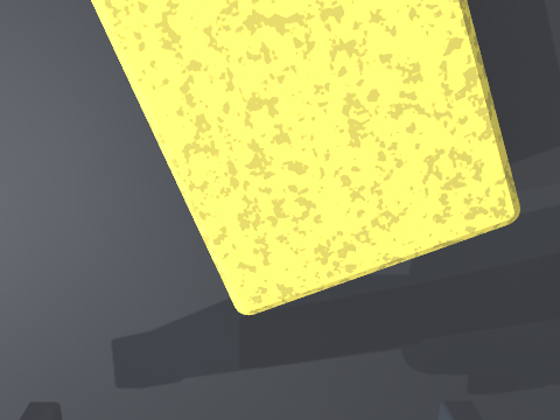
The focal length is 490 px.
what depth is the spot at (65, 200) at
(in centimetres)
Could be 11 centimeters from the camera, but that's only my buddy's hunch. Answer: 13
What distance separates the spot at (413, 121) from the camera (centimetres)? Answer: 8.9
